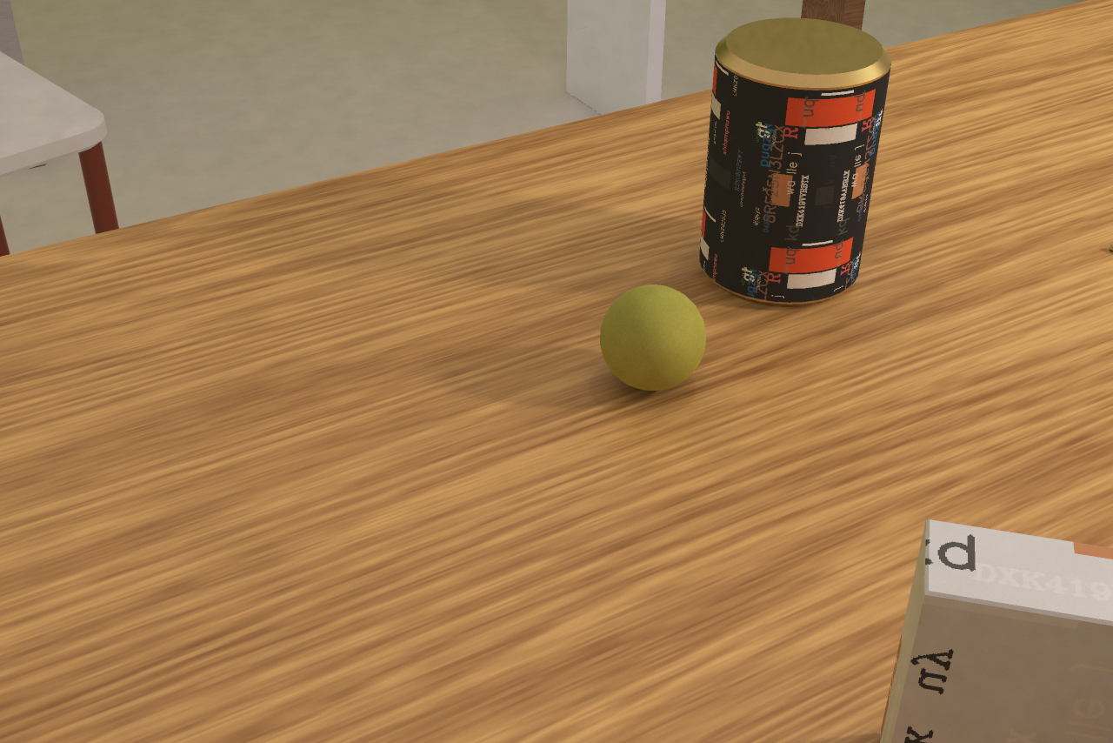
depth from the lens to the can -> 55.6 cm
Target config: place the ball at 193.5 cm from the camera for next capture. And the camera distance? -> 51.9 cm
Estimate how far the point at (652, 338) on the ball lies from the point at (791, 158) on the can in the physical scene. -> 10.4 cm
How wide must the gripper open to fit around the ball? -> 4.1 cm
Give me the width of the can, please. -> 7.2 cm
